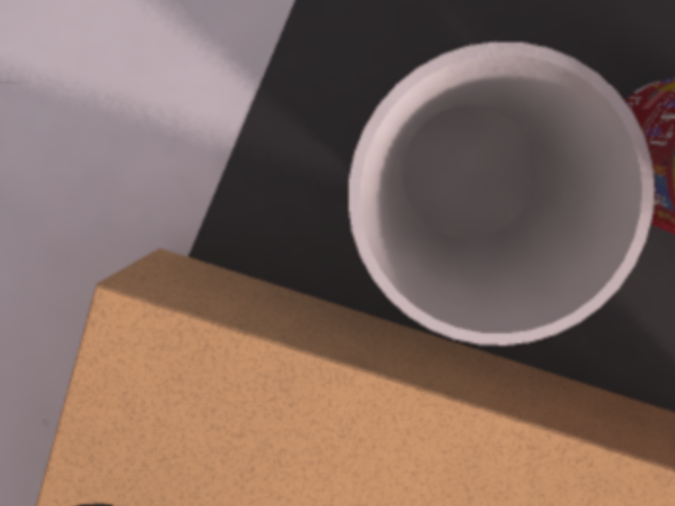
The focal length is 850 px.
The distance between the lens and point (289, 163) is 0.32 m.
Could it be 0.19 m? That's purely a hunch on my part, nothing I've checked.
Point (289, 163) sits 0.32 m from the camera.
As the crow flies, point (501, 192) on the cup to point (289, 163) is 0.08 m.
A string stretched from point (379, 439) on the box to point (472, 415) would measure 0.03 m.
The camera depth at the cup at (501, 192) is 0.31 m.
